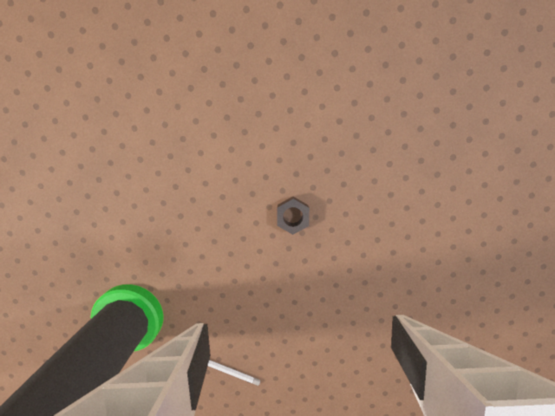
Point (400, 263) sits 421 mm from the camera.
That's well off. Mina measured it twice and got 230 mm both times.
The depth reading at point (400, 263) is 230 mm.
